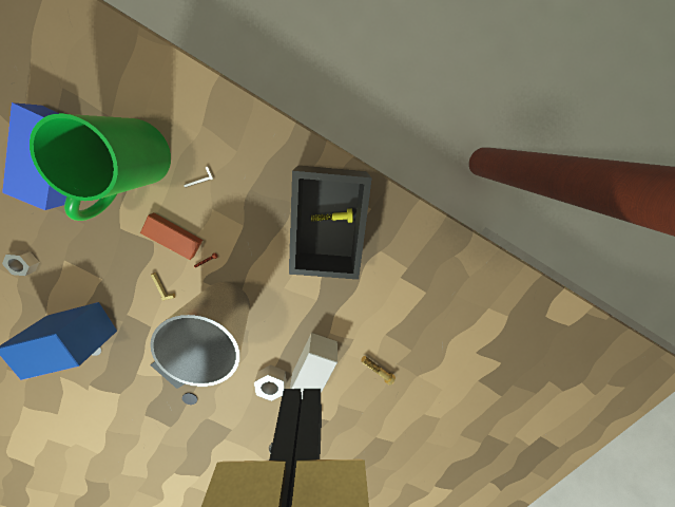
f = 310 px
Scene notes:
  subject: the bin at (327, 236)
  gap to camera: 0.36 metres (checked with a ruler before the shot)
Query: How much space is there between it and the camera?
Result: 0.36 metres.
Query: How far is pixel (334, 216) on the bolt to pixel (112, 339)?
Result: Approximately 0.348 metres.
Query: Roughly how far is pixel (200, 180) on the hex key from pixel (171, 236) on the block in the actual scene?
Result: Approximately 0.073 metres.
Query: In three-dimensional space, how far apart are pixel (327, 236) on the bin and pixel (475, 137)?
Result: Approximately 0.841 metres.
